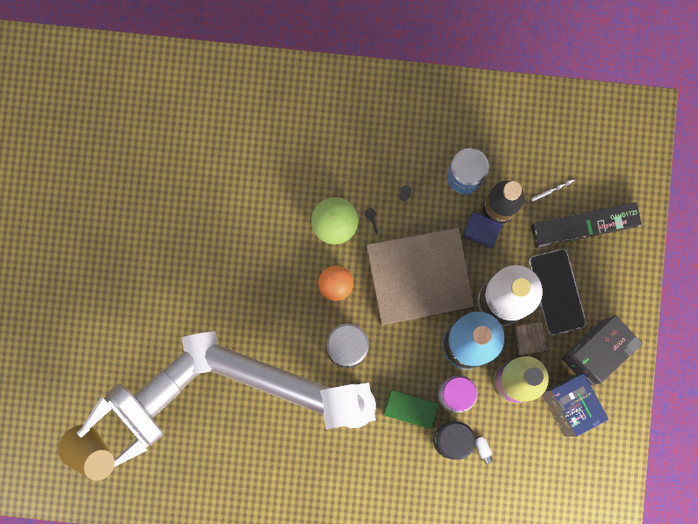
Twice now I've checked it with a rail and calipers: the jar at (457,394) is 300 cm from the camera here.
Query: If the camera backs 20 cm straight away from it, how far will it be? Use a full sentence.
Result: Going by the figure you gave, it's 320 cm.
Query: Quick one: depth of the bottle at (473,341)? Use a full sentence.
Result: The camera is separated from the bottle at (473,341) by 281 cm.
